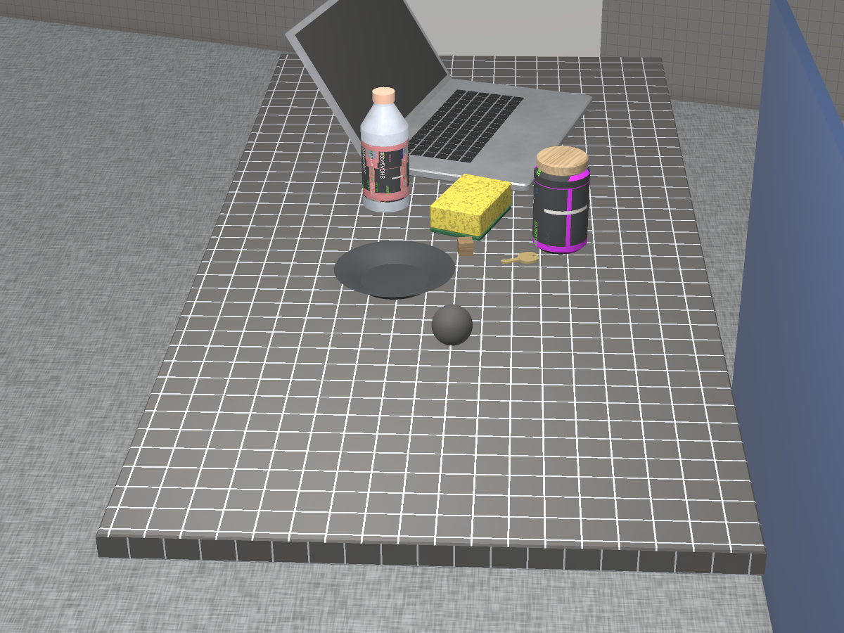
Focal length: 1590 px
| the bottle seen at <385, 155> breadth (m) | 0.06 |
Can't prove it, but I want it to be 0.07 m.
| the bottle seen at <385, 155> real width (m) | 0.06 |
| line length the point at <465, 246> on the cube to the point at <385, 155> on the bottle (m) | 0.18 |
